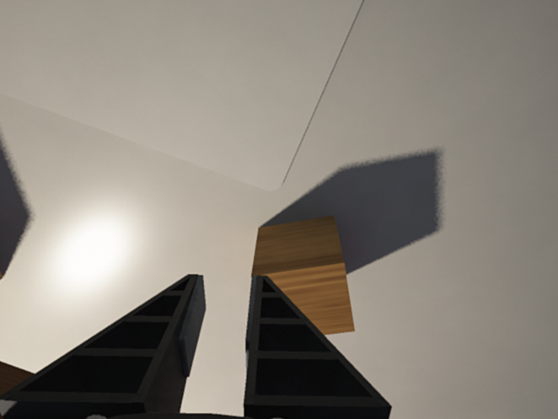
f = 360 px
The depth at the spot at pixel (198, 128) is 23.4 cm.
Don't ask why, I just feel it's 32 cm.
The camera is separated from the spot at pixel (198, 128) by 23.4 cm.
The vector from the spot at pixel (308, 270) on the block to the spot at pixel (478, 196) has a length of 13.4 cm.
